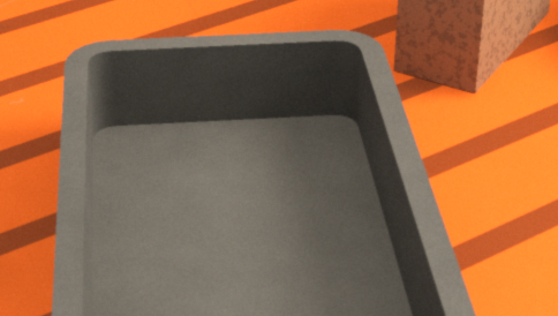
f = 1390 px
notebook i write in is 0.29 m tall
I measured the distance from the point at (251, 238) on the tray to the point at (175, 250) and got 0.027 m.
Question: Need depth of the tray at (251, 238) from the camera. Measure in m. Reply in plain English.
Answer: The camera is 0.481 m from the tray at (251, 238).

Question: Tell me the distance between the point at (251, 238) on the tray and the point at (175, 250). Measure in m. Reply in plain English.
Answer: I'll go with the given 0.027 m.

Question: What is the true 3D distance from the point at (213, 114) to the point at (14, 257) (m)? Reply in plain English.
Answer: I get 0.106 m.

